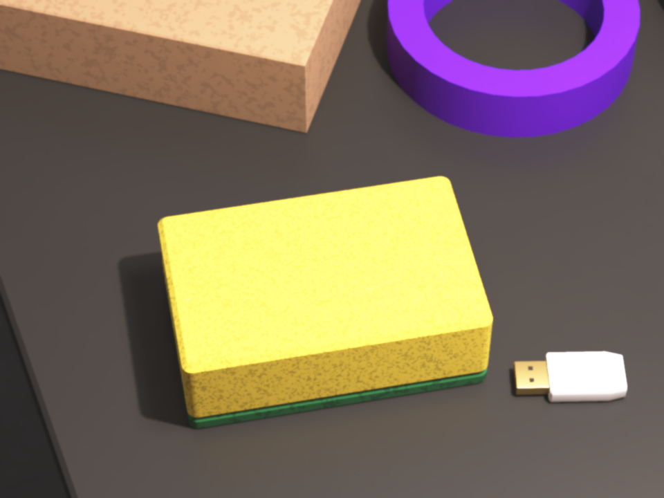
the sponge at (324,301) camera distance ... 625 millimetres
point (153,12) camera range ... 716 millimetres
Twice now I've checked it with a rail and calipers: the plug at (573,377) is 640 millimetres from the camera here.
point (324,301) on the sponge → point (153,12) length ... 162 millimetres
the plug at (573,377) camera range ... 640 millimetres
